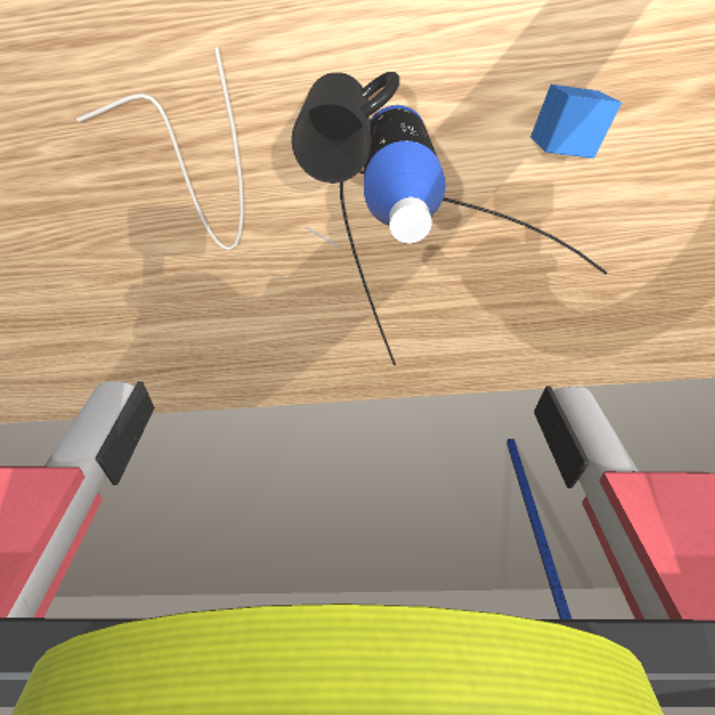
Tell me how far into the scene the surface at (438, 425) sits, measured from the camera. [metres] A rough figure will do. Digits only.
2.12
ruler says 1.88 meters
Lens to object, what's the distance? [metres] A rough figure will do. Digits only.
1.88
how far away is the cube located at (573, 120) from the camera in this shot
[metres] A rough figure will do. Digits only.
0.32
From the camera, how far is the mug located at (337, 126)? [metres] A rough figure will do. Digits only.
0.36
